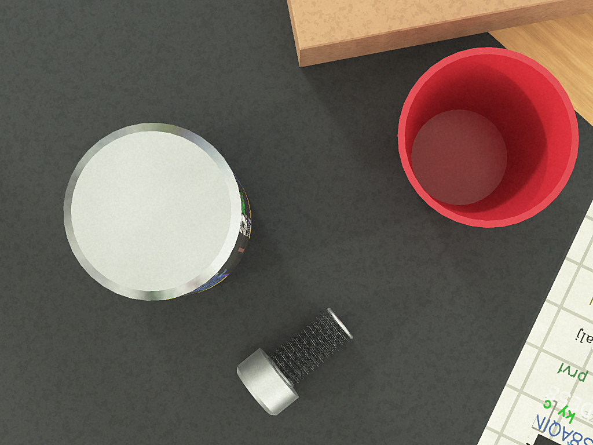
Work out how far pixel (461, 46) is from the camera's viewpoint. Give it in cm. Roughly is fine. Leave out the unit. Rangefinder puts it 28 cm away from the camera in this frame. 28
